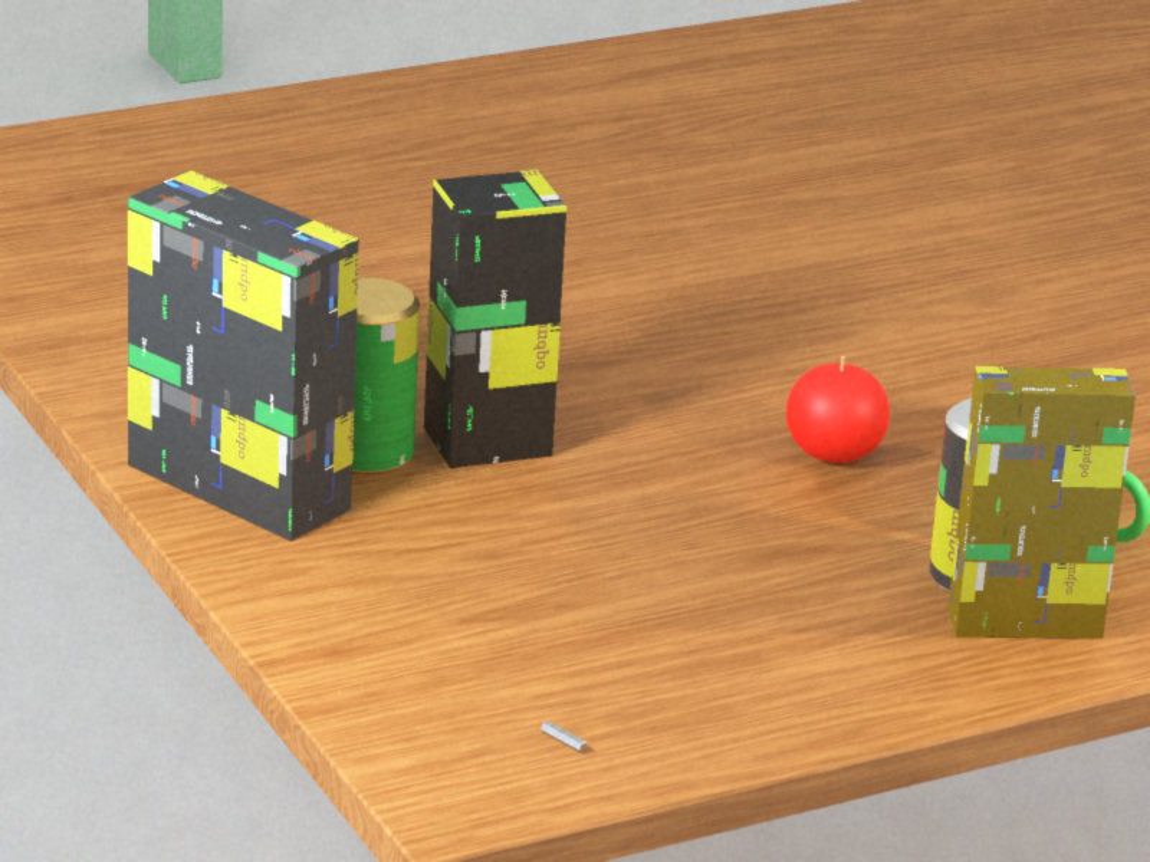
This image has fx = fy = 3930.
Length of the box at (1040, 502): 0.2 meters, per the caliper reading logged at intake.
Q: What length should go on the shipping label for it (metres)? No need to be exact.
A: 0.2
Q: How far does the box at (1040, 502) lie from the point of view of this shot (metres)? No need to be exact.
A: 2.7
